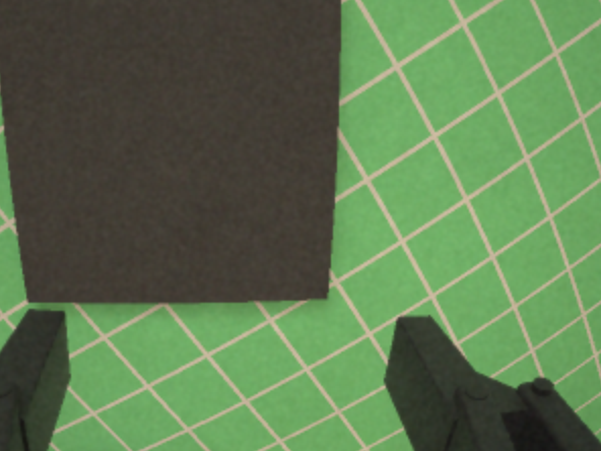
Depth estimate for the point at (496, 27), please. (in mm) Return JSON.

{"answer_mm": 181}

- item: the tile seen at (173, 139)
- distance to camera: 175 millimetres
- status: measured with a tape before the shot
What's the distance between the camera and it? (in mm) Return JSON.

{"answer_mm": 175}

